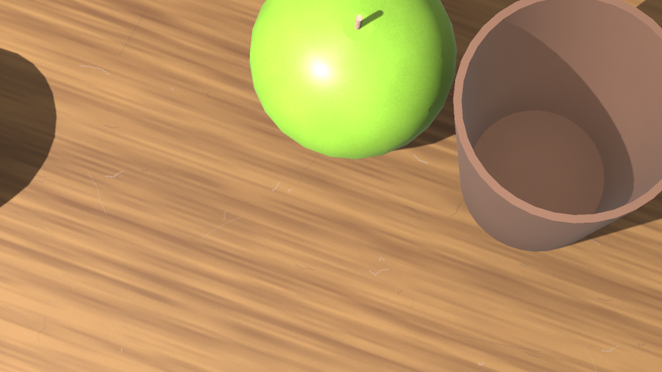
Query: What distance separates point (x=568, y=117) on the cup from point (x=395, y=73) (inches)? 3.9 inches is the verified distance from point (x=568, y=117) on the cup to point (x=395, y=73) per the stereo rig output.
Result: 3.9 inches, going by the figure you gave.
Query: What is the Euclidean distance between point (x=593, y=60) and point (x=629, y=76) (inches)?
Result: Straight line: 0.6 inches.
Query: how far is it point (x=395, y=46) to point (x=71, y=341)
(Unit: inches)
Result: It comes to 7 inches.
